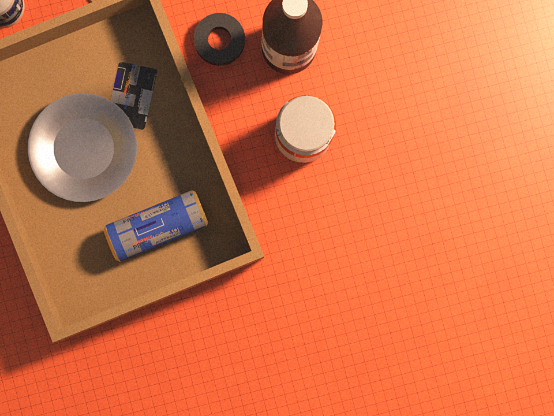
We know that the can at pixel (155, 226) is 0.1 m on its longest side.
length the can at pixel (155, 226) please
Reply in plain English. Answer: Based on your figure, 0.1 m.
